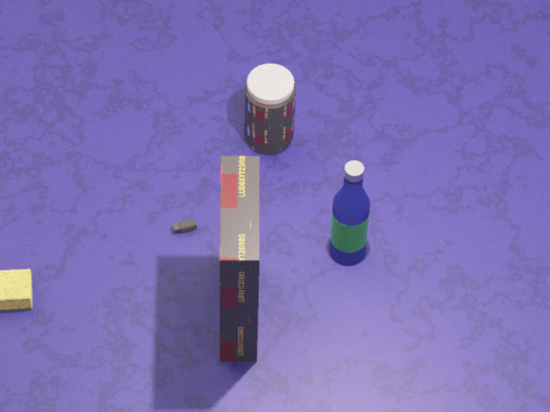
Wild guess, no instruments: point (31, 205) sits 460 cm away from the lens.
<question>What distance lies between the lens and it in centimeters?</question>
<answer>371 cm</answer>
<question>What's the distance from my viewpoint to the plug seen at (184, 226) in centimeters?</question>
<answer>368 cm</answer>
